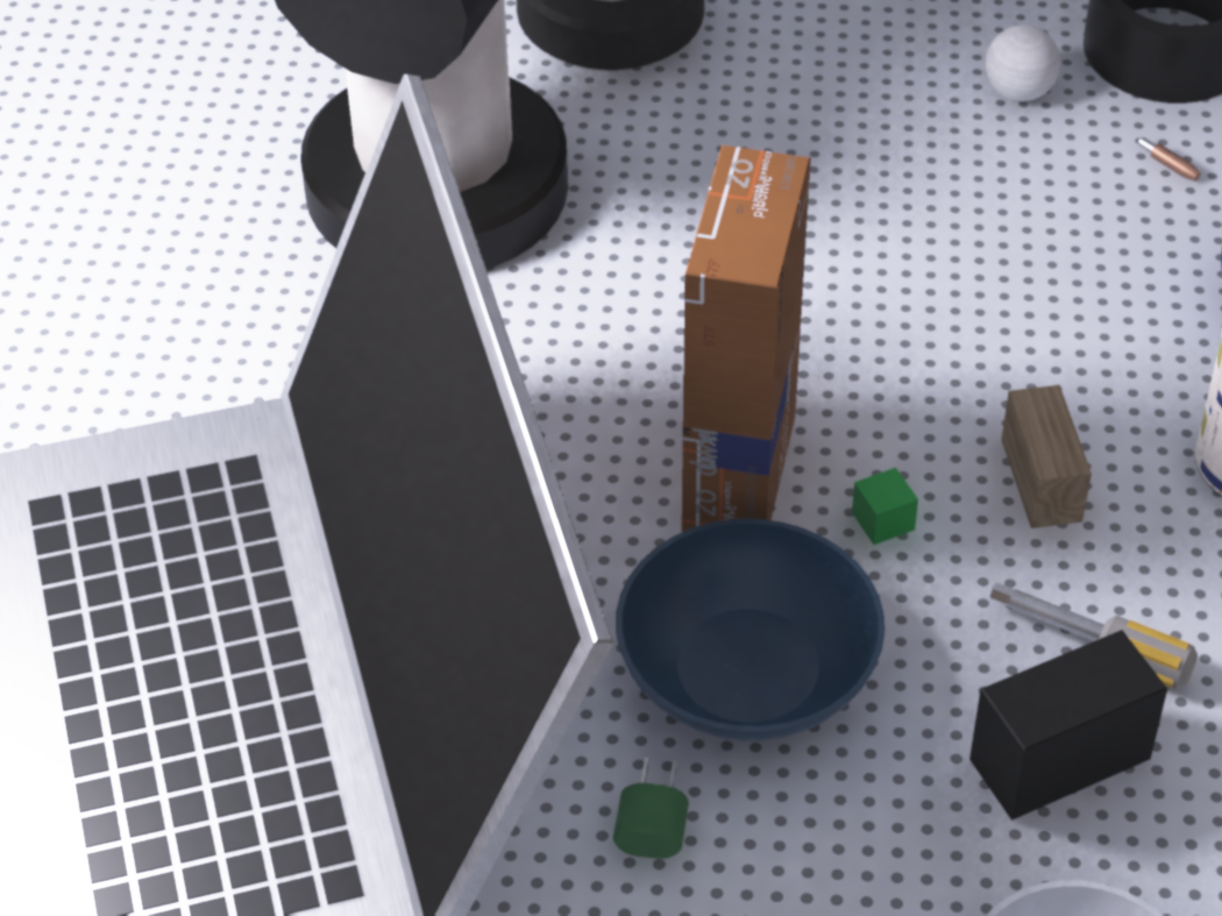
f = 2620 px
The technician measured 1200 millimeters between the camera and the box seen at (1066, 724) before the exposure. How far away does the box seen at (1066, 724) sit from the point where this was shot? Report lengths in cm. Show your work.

Distance from the camera ≈ 120.0 cm (from the question)
Answer: 120.0 cm
